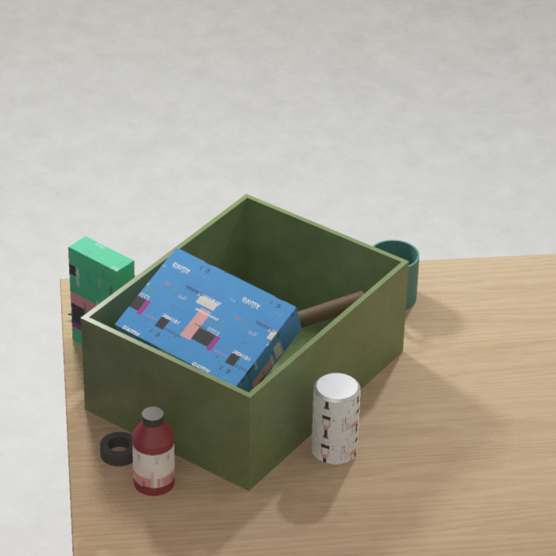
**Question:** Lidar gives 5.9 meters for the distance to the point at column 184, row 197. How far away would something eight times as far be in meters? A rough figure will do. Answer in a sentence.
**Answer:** It works out to 47.2 meters.

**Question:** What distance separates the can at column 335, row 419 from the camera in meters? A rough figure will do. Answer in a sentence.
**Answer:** The can at column 335, row 419 has a depth from the camera of 3.6 meters.

